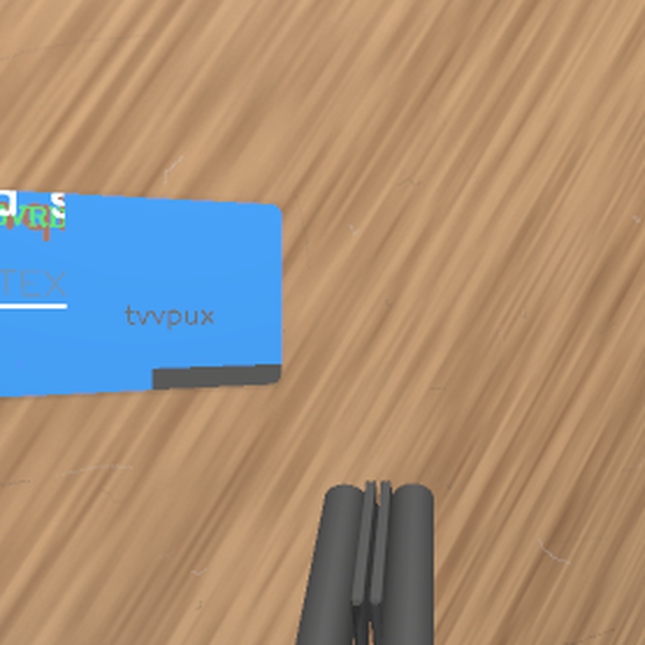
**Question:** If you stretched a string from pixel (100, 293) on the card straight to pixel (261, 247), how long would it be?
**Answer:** 0.044 m

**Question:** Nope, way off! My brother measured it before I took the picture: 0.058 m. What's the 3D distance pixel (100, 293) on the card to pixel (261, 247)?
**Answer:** 0.058 m

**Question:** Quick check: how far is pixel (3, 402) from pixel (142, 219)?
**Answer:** 0.078 m

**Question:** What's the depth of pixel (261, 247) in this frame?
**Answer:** 0.253 m

